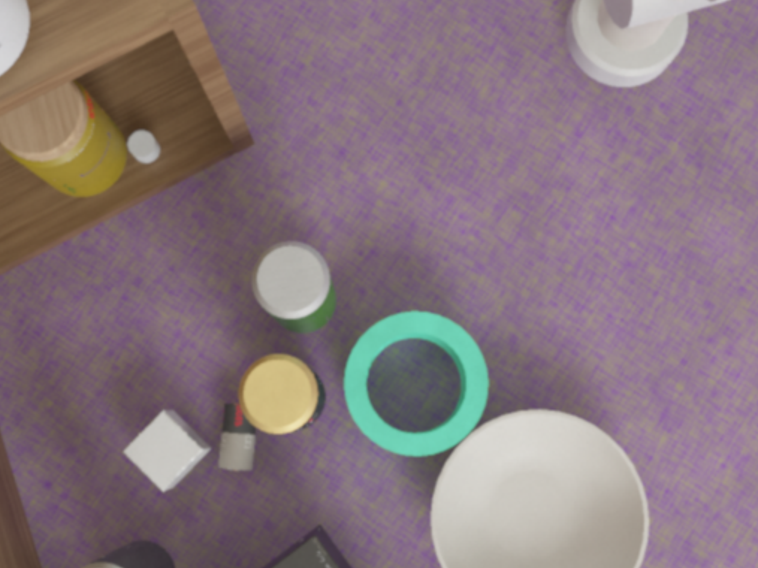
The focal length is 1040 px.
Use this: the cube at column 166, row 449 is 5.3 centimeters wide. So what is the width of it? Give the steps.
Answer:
Actual span = 5.3 cm (as stated)
There's nothing to calculate: the width is 5.3 cm.
